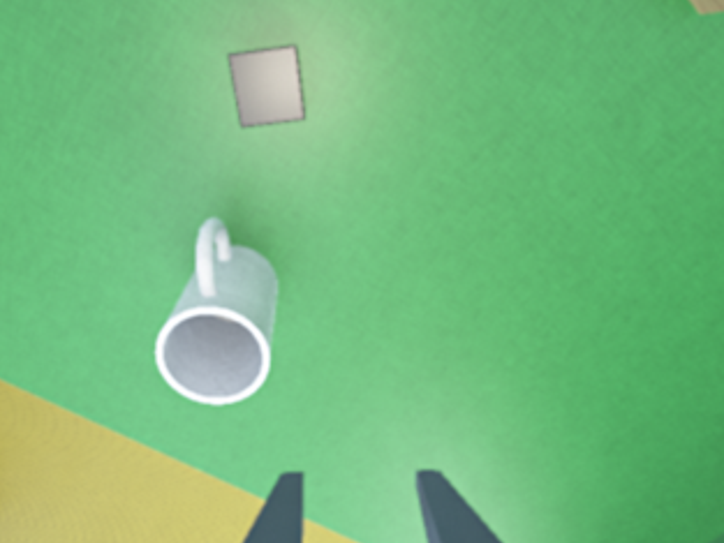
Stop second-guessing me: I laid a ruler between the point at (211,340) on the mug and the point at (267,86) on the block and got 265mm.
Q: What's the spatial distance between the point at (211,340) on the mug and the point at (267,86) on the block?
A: 265mm
